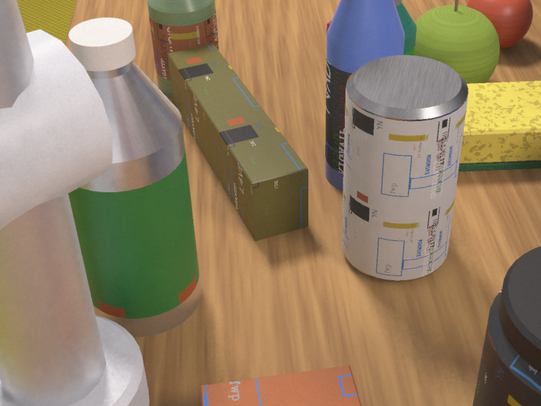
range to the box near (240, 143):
55 cm
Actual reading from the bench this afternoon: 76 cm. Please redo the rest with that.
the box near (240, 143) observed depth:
76 cm
